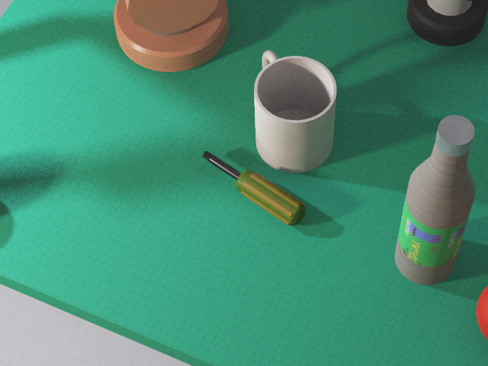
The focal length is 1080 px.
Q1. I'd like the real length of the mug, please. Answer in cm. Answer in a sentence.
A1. It's about 12.3 cm long.

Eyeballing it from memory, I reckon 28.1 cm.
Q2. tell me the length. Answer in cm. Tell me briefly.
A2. 12.3 cm end to end.

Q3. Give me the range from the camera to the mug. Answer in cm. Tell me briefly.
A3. 116.4 cm, roughly.

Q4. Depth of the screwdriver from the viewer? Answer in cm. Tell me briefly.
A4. Approximately 109.6 cm.

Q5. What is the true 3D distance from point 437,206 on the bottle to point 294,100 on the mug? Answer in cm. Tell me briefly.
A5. About 27.1 cm.

